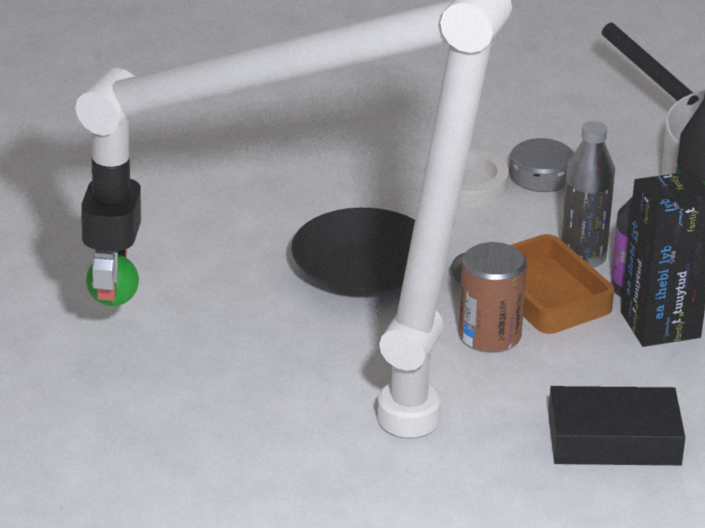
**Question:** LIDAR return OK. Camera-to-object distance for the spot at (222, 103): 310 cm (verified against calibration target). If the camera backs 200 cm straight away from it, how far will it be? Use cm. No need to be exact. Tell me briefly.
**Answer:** That would be 510 cm.

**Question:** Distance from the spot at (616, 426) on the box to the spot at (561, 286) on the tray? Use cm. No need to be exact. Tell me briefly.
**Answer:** It comes to 34 cm.

